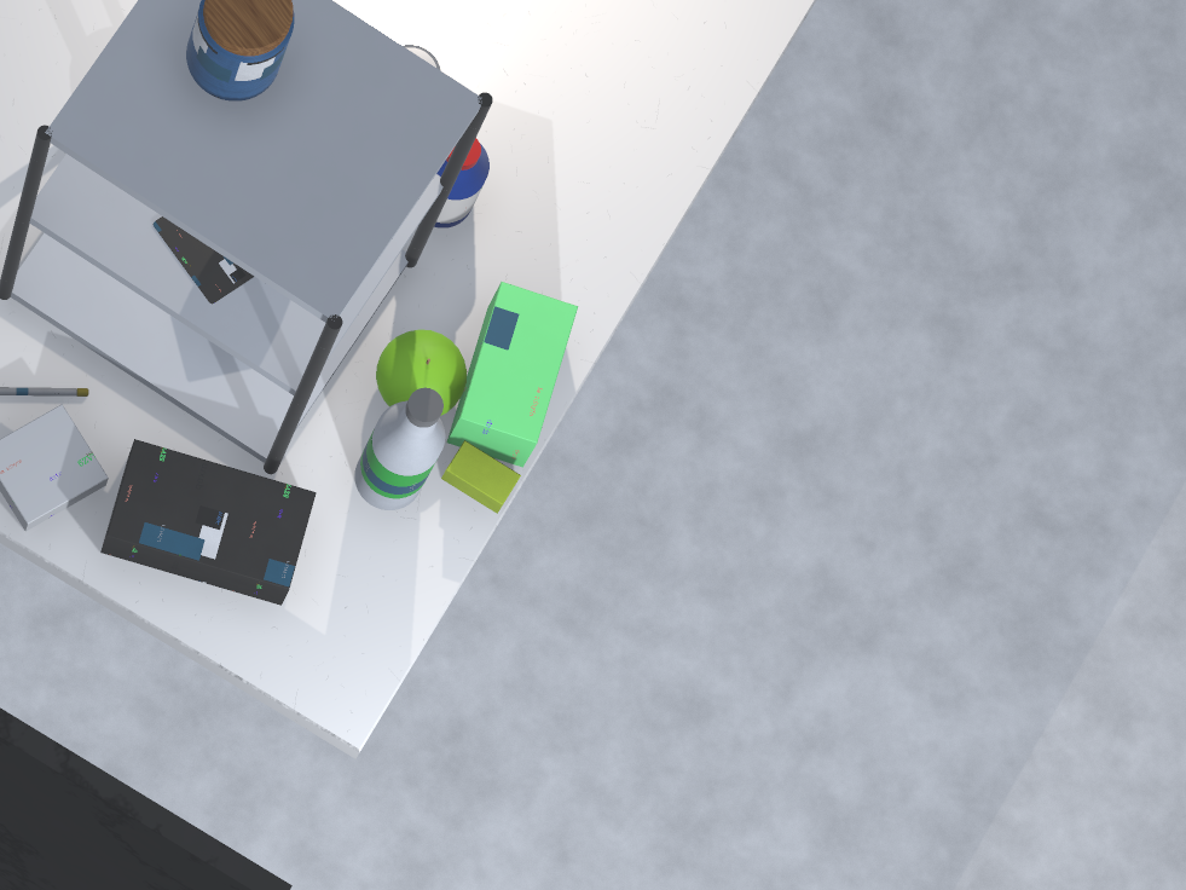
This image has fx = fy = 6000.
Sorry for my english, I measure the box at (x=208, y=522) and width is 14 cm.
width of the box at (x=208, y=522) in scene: 14 cm
